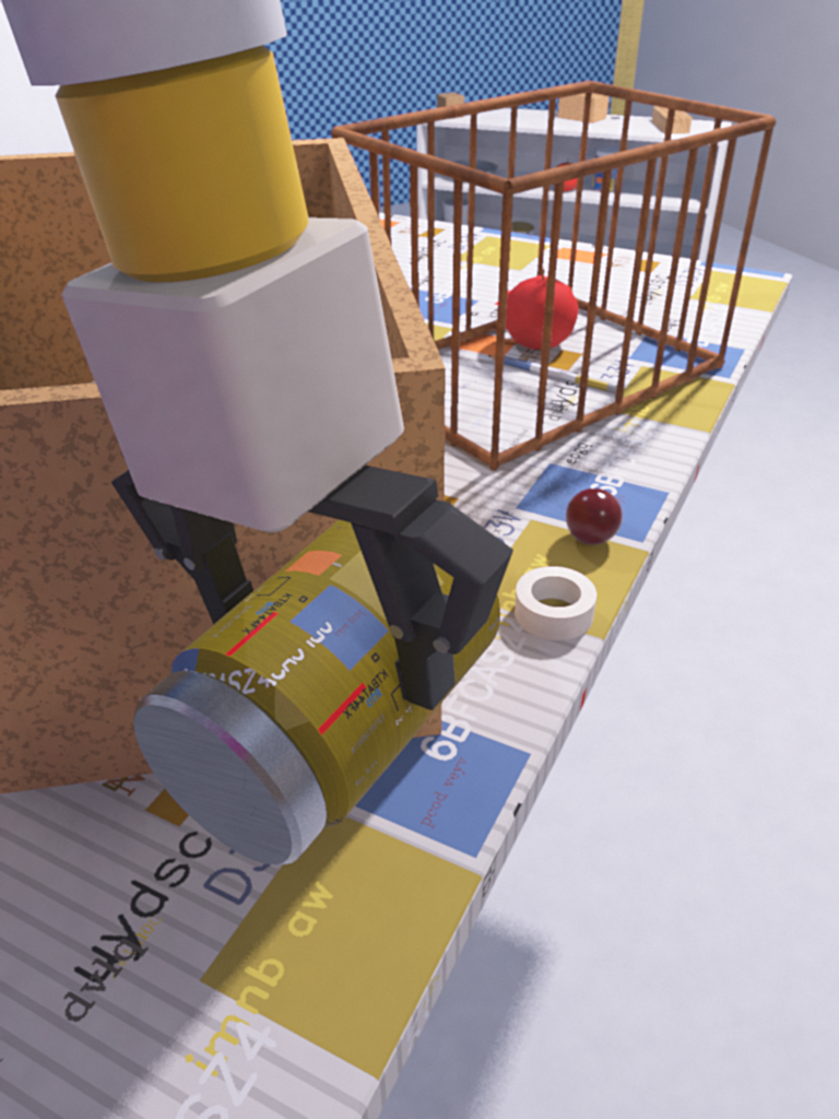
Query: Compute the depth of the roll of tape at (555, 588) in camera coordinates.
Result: ~59 cm.
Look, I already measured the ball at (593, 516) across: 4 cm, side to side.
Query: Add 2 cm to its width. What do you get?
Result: 6 cm.
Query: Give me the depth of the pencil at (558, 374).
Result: ~88 cm.
